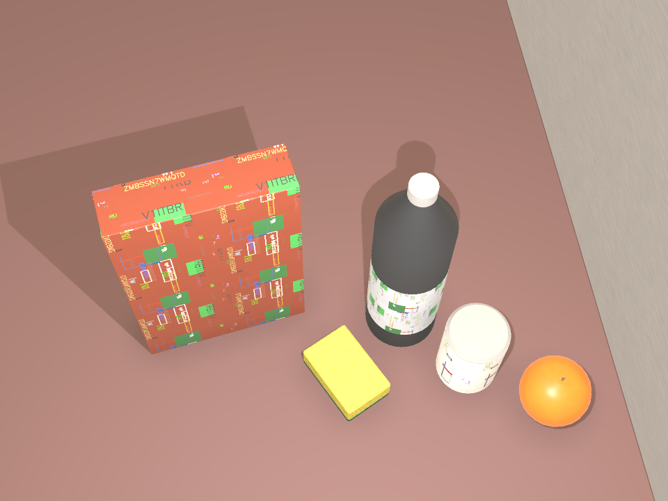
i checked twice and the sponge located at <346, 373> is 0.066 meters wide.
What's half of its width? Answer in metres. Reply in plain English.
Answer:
It works out to 0.033 meters.
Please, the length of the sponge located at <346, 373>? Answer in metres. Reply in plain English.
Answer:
The true length of the sponge located at <346, 373>, not its pixel size, is 0.099 meters.
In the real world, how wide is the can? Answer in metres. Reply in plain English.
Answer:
The span of the can from edge to edge is 0.071 meters.
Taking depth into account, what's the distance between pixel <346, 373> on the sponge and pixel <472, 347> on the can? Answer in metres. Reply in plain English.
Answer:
A string stretched from pixel <346, 373> on the sponge to pixel <472, 347> on the can would measure 0.159 meters.
